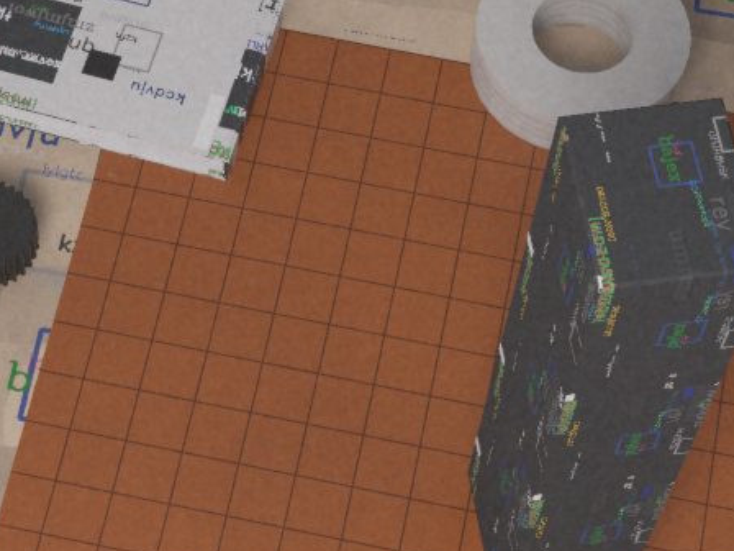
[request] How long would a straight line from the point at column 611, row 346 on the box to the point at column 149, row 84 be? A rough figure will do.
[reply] 25 cm.
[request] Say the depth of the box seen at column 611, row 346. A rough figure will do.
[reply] 52 cm.
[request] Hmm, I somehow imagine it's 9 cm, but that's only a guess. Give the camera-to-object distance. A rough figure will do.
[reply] 52 cm.
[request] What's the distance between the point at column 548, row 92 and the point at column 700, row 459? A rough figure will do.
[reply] 12 cm.
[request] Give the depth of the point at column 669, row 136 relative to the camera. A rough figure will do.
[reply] 52 cm.
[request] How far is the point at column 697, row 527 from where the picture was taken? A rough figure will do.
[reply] 68 cm.
